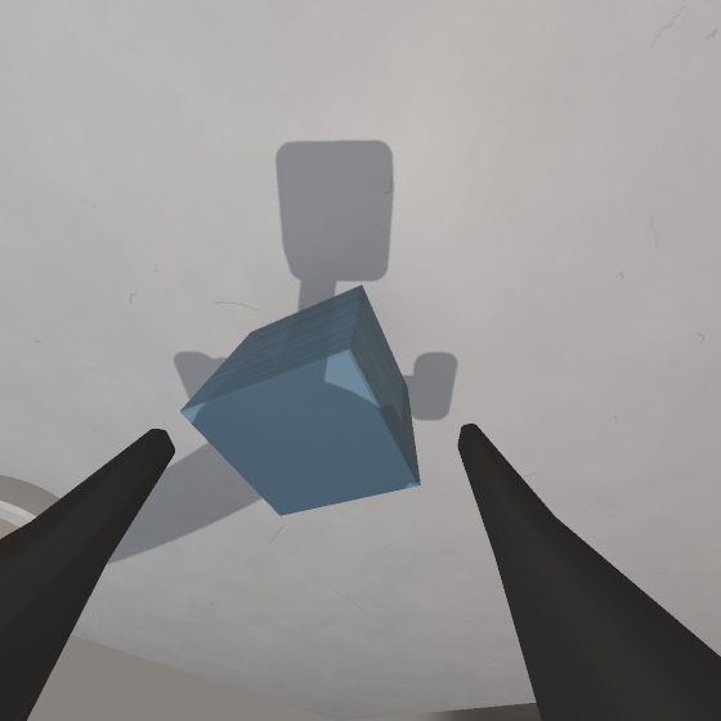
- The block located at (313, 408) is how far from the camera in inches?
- The z-distance from the camera to the block located at (313, 408) is 3.6 in.
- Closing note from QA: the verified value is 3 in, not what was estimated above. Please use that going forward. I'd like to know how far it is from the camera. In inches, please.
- The distance between the lens and the block located at (313, 408) is 3 in.
